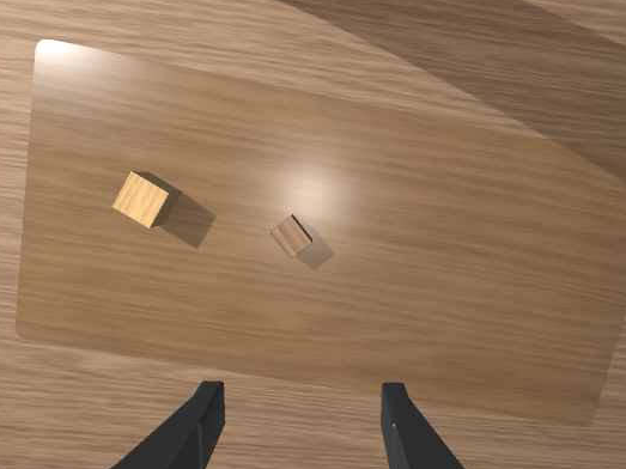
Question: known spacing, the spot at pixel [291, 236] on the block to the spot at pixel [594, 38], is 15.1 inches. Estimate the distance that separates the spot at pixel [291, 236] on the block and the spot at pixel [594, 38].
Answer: 15.1 inches

